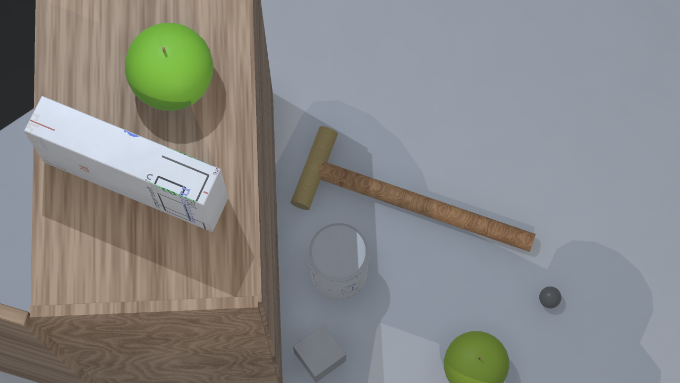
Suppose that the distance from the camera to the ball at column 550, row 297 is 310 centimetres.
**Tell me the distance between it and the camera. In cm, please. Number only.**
310

